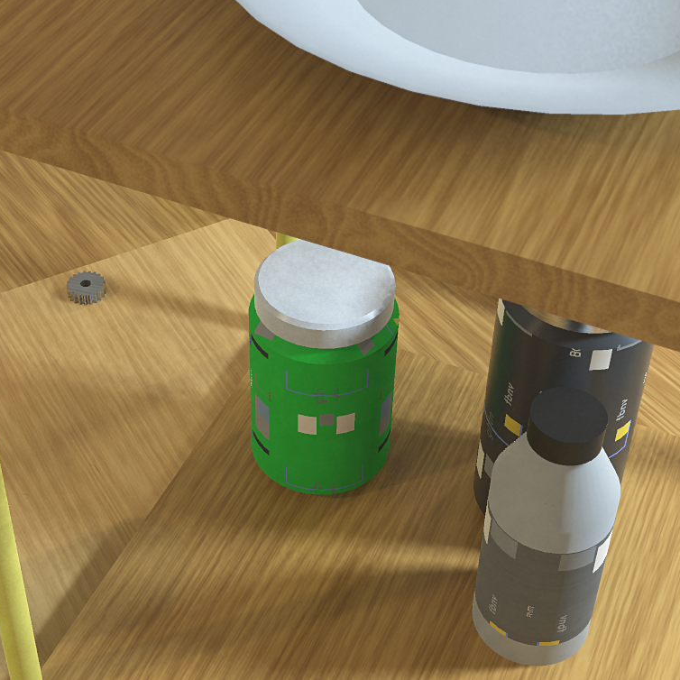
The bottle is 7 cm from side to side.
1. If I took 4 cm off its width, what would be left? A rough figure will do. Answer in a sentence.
That would be 3 cm.
